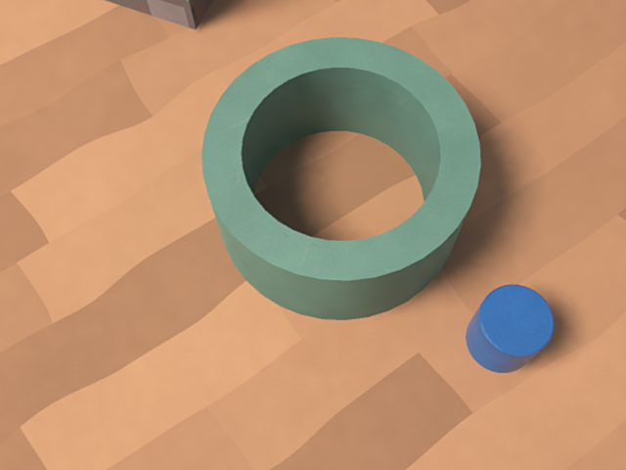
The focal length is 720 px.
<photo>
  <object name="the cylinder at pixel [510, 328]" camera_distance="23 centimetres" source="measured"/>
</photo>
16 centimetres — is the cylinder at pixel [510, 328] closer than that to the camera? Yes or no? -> no
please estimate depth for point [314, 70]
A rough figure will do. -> 25 centimetres
